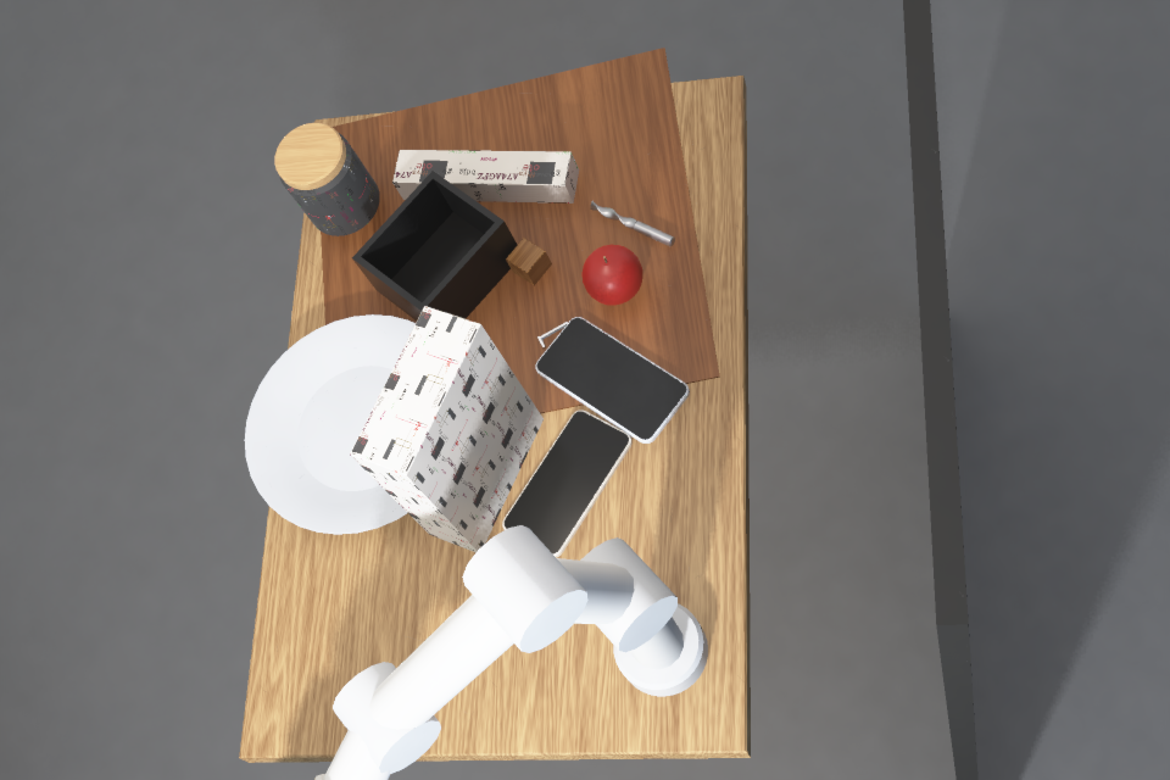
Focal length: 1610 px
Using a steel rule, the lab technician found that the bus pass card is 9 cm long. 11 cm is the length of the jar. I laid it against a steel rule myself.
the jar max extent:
11 cm
